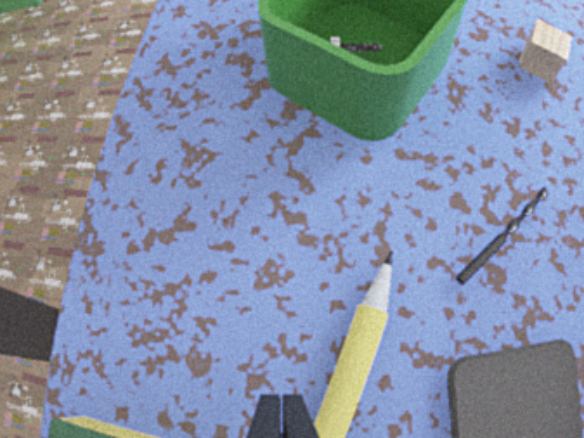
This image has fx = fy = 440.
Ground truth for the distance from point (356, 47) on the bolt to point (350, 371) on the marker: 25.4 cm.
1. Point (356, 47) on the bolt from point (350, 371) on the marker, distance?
25.4 cm
